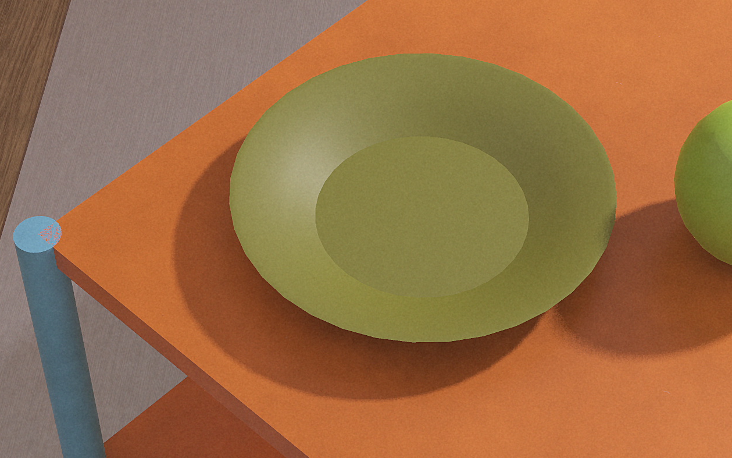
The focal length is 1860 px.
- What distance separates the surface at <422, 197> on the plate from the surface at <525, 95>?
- 6.5 cm
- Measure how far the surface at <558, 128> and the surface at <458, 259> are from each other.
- 7.6 cm
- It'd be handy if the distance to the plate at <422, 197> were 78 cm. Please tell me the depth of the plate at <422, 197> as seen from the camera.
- 77.2 cm
